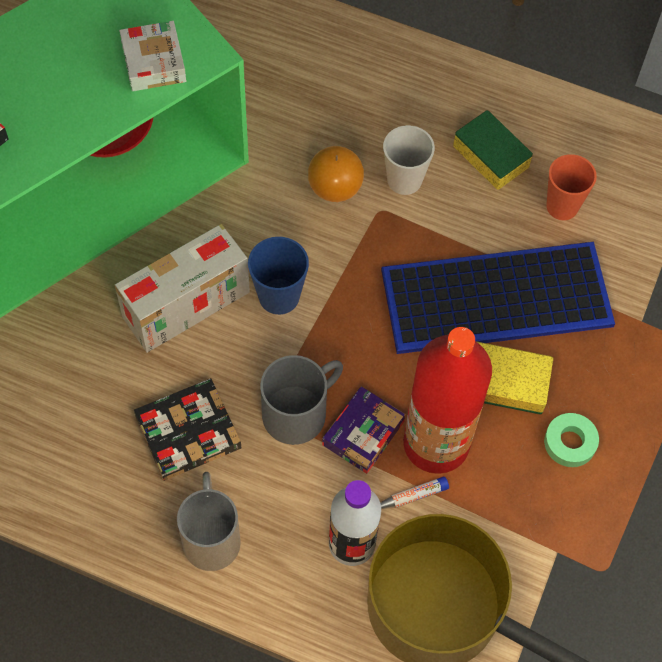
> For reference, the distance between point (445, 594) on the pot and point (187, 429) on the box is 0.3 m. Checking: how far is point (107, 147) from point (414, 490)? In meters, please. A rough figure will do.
0.5 m
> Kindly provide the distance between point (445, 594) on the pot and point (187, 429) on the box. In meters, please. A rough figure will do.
0.3 m
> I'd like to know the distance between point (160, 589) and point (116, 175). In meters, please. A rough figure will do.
0.5 m
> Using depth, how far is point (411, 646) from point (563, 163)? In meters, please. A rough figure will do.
0.6 m
